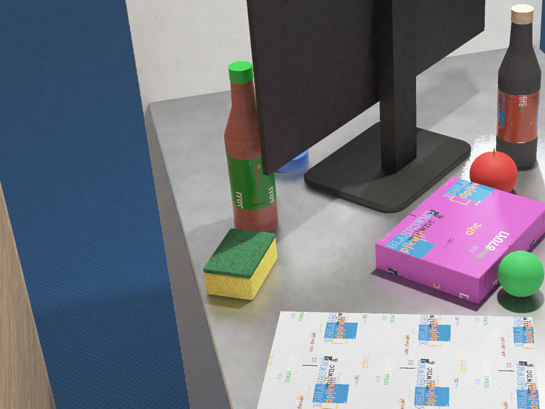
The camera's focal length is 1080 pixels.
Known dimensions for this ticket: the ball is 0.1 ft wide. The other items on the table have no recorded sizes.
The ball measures 0.1 ft across.
